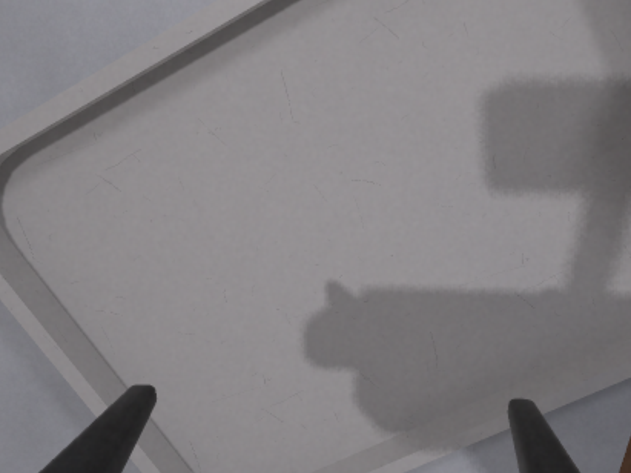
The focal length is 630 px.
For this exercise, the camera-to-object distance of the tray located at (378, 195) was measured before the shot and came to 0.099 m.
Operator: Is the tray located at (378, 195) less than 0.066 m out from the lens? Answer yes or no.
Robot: No
